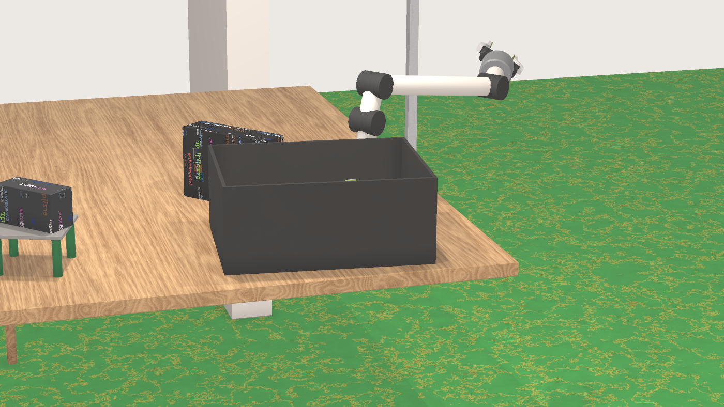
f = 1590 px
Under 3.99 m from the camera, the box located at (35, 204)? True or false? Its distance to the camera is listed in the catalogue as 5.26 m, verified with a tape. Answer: false
